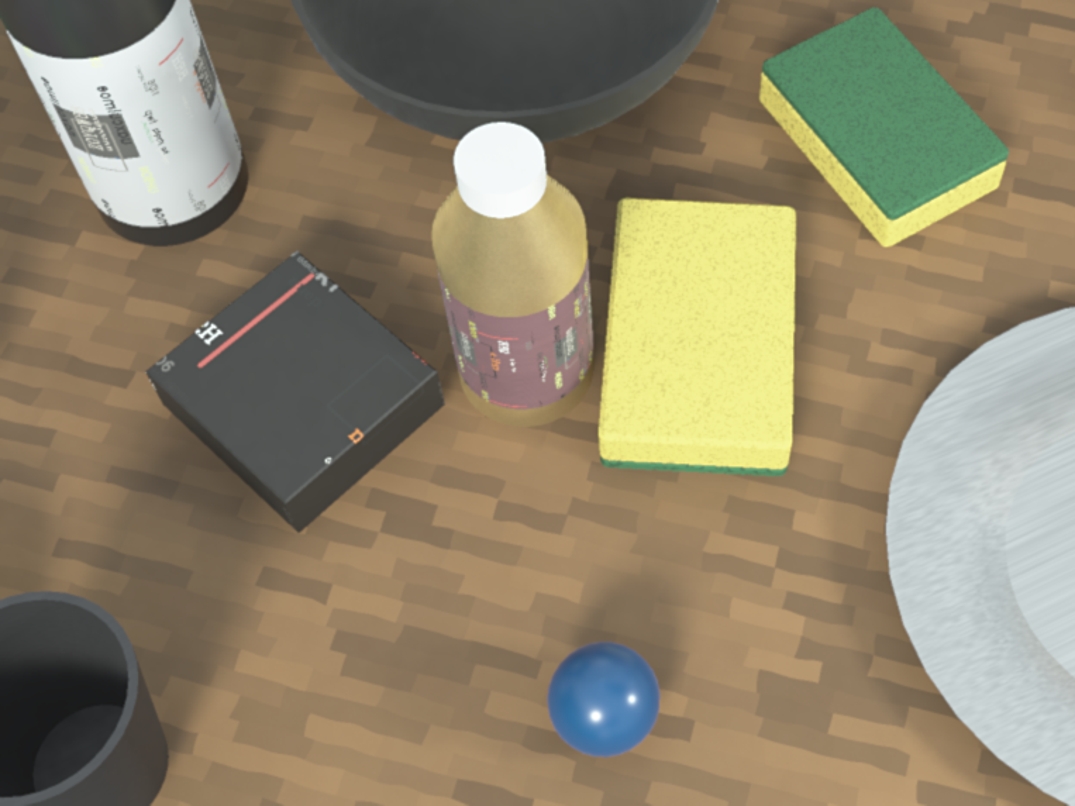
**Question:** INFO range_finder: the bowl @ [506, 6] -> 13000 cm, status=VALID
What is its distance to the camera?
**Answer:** It looks closer to 75.6 cm, so I'd double-check that 13000 cm.

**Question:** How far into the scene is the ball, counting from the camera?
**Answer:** About 55.3 cm from the camera.

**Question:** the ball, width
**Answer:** Looks like 3.8 cm.

